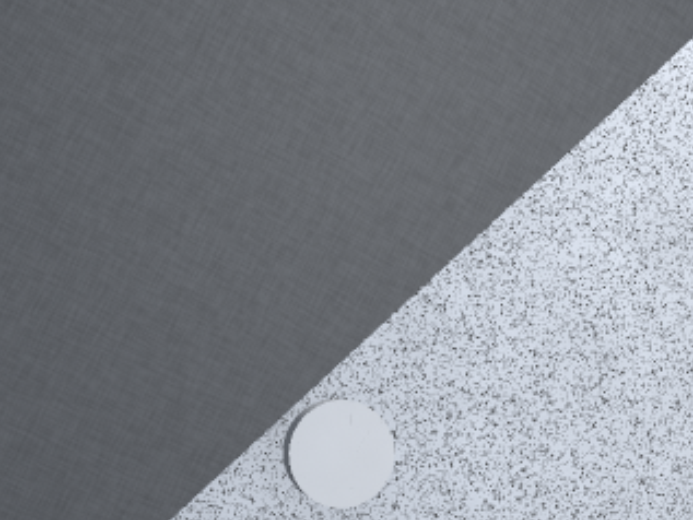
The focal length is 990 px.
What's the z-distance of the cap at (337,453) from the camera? 354 mm
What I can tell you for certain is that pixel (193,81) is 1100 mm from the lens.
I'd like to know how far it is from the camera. 1100 mm
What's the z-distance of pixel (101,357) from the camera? 1042 mm
